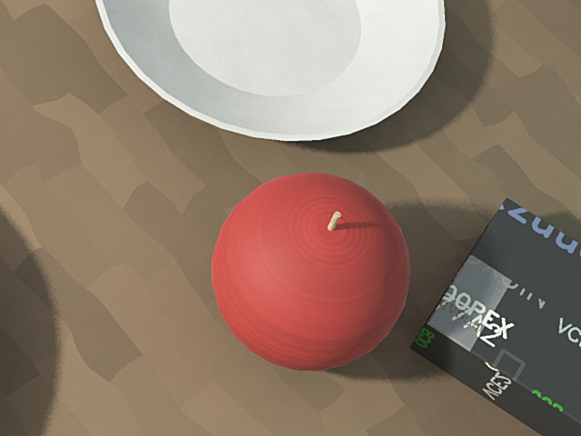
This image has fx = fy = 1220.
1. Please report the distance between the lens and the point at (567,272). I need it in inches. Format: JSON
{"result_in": 20.1}
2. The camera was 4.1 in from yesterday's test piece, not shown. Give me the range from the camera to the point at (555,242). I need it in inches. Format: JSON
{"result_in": 20.4}
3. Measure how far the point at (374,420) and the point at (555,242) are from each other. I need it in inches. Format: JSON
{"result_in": 4.3}
